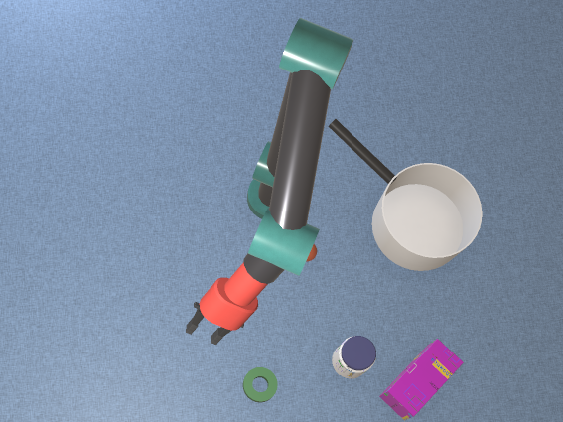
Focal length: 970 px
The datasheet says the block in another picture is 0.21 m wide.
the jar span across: 0.07 m
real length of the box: 0.16 m
